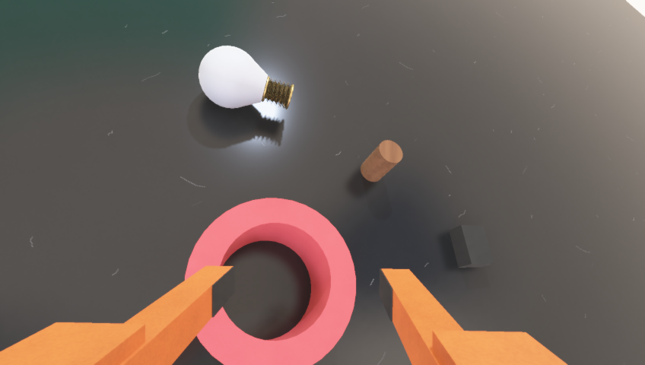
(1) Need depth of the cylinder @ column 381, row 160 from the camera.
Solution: Around 295 mm
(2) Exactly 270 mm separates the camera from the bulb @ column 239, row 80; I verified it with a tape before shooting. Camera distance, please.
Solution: 270 mm
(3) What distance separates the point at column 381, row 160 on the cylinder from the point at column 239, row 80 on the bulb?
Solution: Around 148 mm
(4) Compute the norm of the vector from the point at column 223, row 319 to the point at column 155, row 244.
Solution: Around 91 mm
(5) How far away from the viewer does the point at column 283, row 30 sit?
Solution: Around 384 mm
